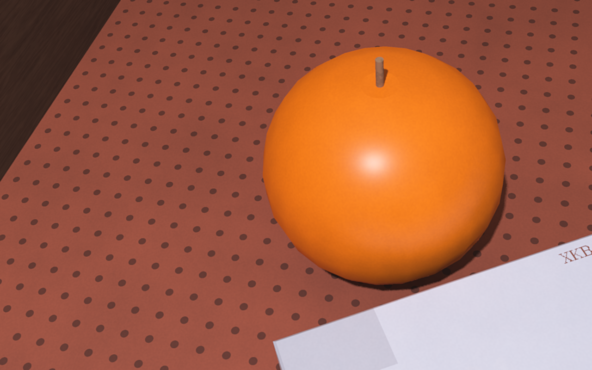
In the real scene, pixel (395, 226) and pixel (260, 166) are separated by 105 mm, point to point.
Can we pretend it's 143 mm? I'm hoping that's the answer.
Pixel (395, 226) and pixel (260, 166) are 105 mm apart.
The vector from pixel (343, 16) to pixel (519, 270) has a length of 190 mm.
